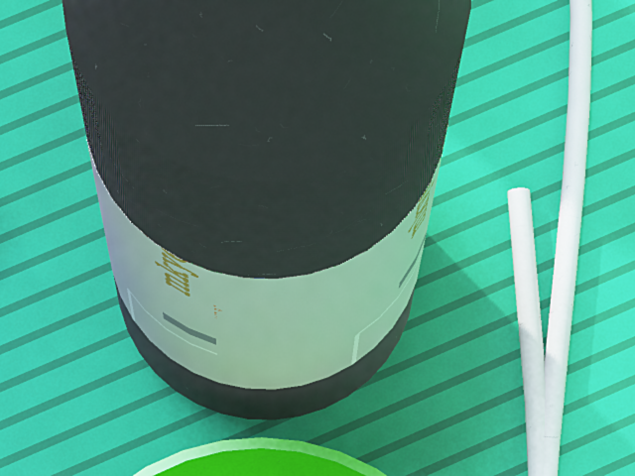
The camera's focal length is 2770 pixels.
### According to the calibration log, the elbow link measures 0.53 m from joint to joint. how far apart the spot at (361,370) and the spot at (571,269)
around 0.073 m

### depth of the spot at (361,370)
around 0.786 m

